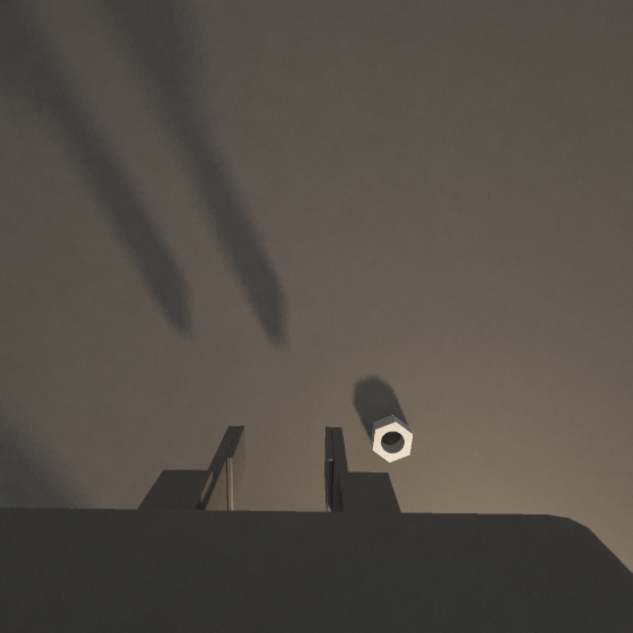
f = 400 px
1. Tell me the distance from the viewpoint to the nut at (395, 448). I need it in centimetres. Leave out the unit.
17.9
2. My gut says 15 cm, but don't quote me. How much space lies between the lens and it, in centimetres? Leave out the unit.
17.9
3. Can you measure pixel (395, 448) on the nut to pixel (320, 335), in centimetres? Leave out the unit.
6
